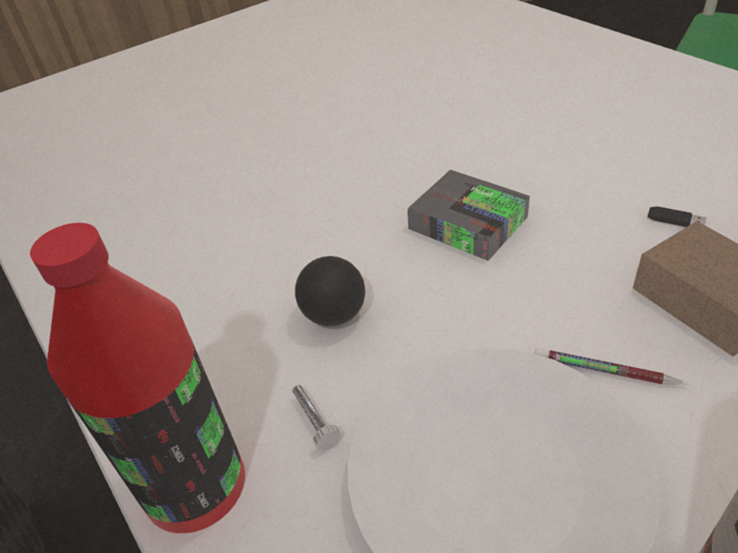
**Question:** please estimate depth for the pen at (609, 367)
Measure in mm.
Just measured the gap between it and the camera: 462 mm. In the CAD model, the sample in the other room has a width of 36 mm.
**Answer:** 462 mm

